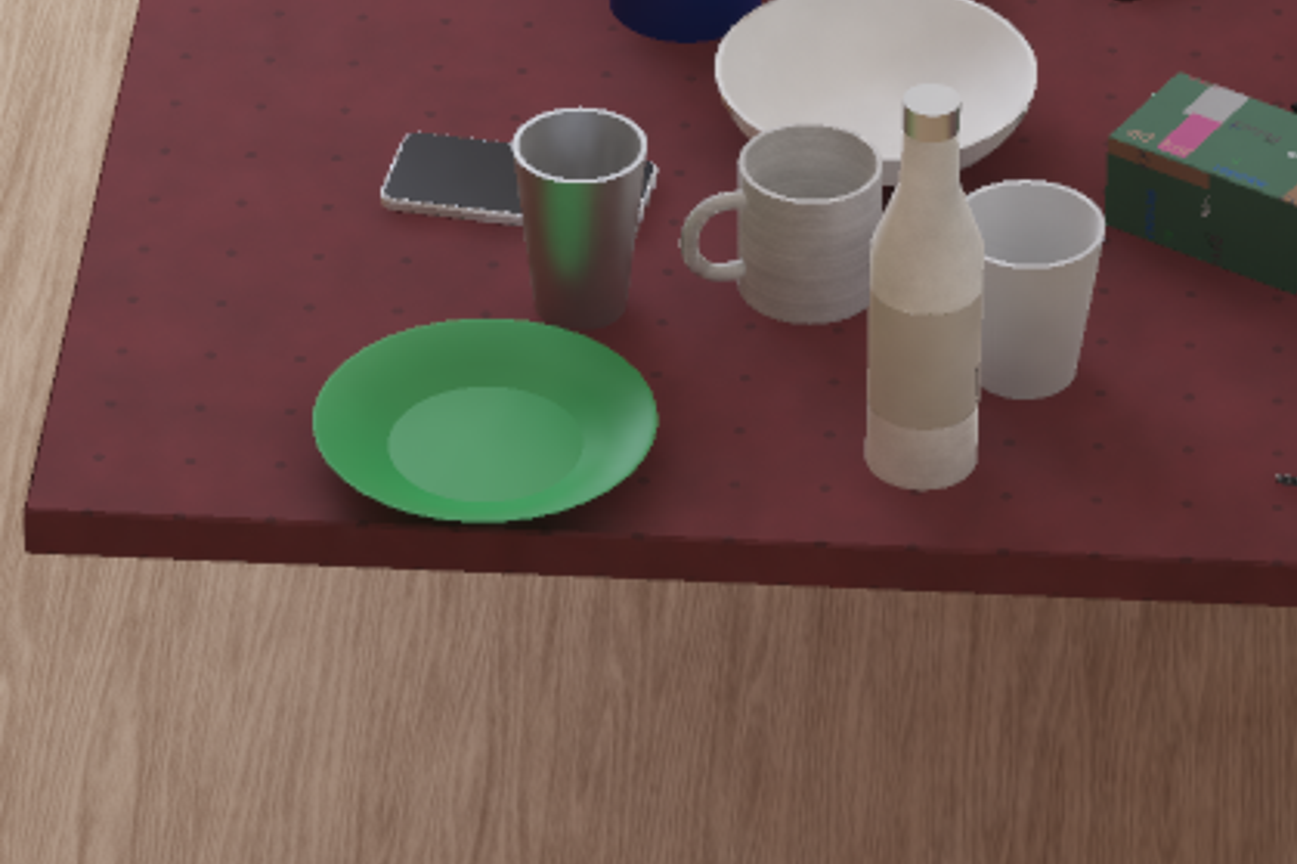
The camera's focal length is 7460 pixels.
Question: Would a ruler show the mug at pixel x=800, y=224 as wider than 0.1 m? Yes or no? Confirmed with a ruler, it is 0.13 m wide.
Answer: Yes

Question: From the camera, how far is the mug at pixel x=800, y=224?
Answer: About 5.59 m

